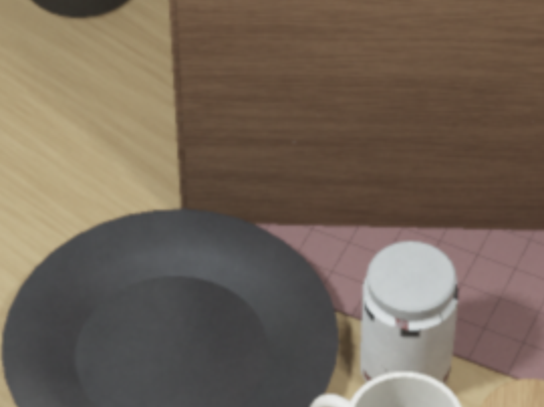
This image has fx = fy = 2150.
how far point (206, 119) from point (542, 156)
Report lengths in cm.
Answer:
I'd say 27 centimeters.
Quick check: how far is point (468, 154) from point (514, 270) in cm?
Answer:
roughly 11 centimeters
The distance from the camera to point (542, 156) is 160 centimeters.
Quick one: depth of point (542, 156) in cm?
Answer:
Depth: 160 centimeters.
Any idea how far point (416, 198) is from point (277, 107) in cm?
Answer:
Straight line: 15 centimeters.
